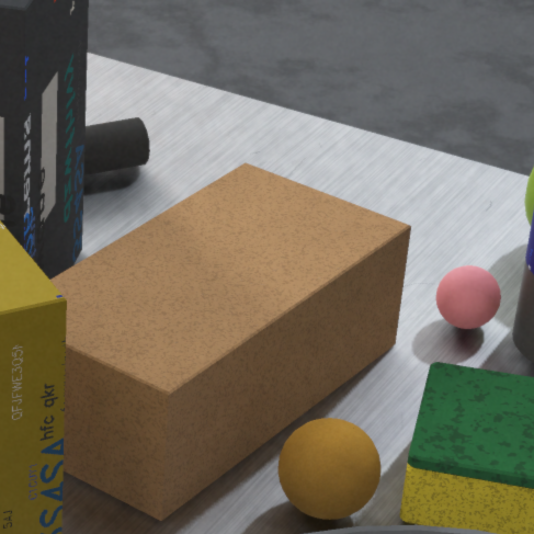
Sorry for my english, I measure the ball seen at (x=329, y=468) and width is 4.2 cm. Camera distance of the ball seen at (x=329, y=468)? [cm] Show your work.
True size = 4.2 cm, as given
Edges: (279, 468), (379, 468)
Size in pixels = 379 − 279 = 100 px
Focal length ≈ 1980 px
Distance from the camera = focal length × true size ÷ size in pixels = 1980 × 4.2 ÷ 100 = 83.2 cm
